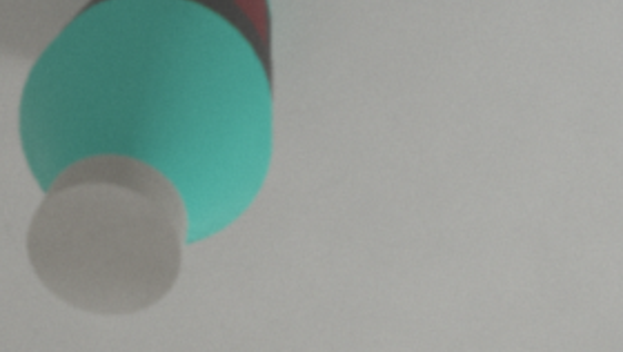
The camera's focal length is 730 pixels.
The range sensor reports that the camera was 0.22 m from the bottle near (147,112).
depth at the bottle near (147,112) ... 0.22 m.
